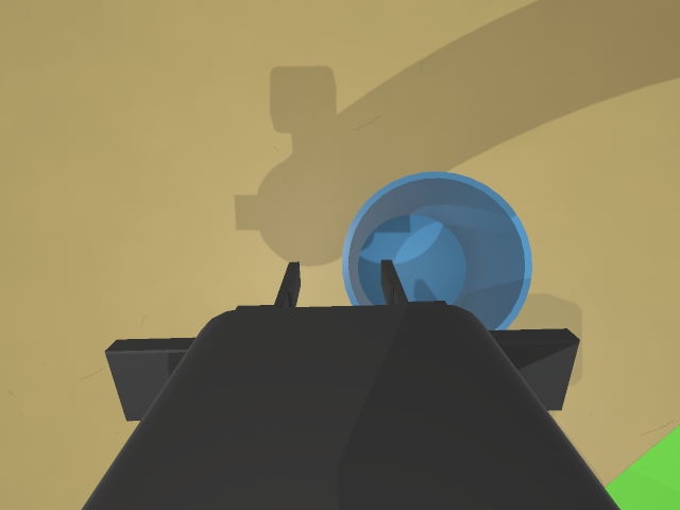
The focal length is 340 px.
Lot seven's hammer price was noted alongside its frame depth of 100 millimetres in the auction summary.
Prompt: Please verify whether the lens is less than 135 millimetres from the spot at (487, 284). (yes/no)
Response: no

